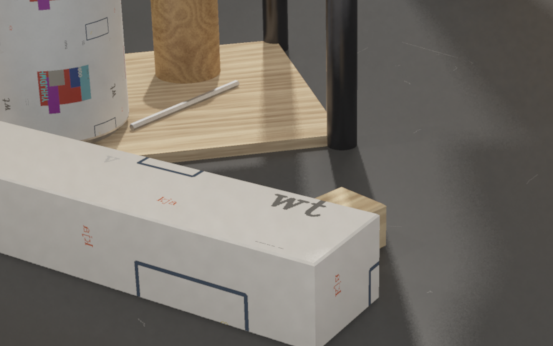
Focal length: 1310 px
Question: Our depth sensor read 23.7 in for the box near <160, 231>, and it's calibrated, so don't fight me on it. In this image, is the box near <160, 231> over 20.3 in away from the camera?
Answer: yes

